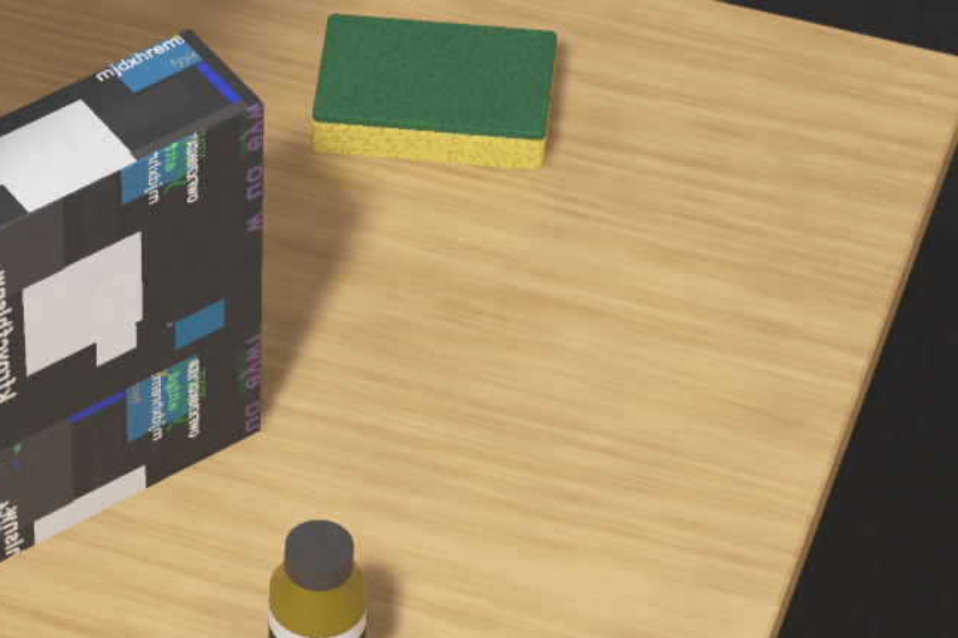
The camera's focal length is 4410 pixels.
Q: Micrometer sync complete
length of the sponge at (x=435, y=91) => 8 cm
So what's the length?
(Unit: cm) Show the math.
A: Real size = 8.0 cm (as stated)
Answer: 8.0 cm
